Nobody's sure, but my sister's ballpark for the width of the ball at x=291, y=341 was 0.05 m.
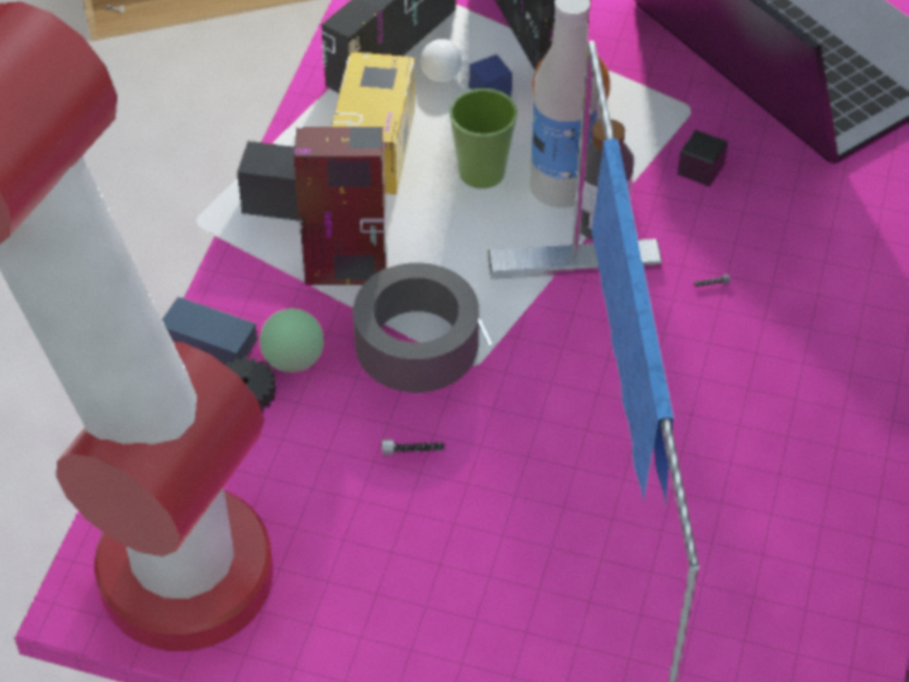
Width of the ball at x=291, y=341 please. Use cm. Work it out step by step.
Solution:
Depth ~ 164.2 cm
Edges: (260, 341), (322, 341)
Span in pixels = 322 - 260 = 62 px
Focal length ~ 1860 px
Real span = depth * span in pixels / focal length = 164.2 * 62 / 1860 = 5.5 cm
